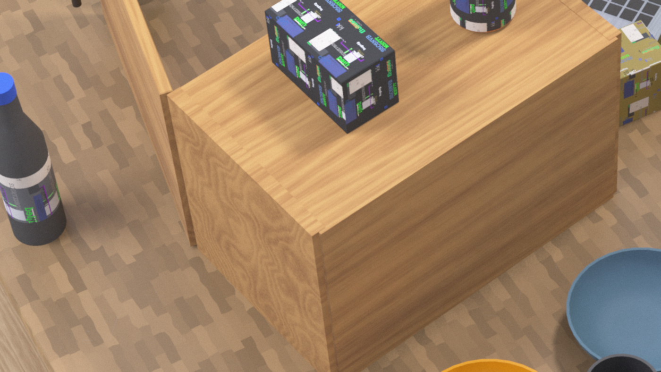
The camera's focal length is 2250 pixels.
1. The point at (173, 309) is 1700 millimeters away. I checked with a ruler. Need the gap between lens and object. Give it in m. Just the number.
1.7
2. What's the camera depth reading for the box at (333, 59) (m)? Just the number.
1.53
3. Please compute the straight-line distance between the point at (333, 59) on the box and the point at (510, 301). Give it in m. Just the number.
0.26
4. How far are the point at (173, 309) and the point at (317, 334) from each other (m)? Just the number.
0.14
